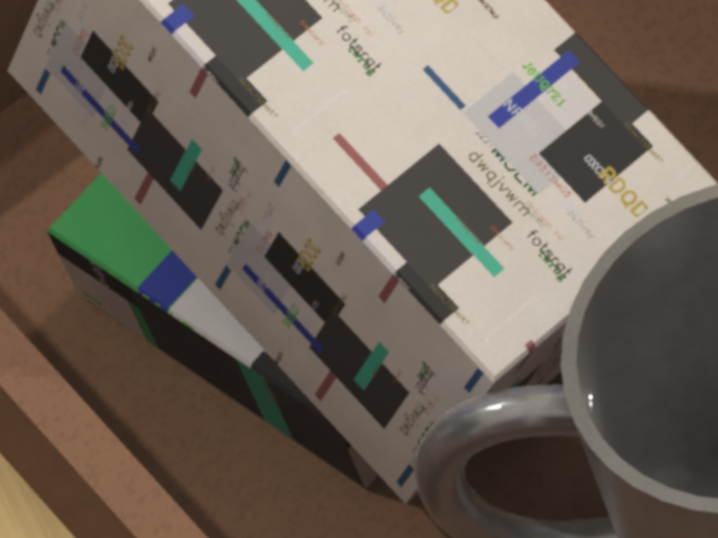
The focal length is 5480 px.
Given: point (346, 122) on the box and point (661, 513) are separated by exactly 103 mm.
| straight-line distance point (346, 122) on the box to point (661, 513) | 103 mm |
